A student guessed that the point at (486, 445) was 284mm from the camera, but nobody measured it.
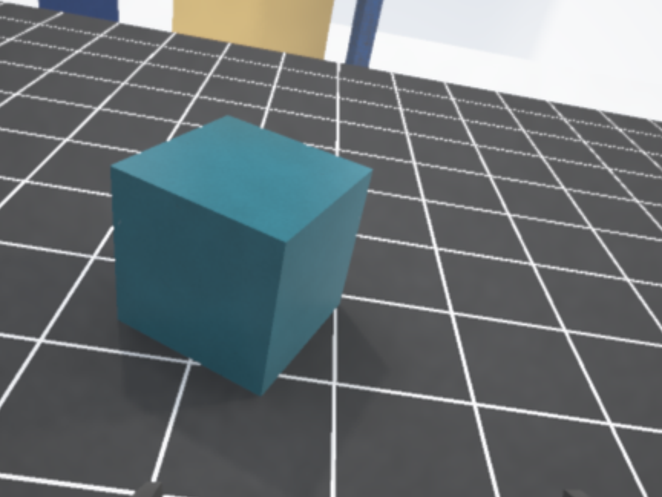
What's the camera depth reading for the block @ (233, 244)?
120mm
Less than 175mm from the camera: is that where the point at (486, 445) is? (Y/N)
Y
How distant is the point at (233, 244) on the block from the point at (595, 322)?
134mm
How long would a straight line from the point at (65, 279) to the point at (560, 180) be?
238mm
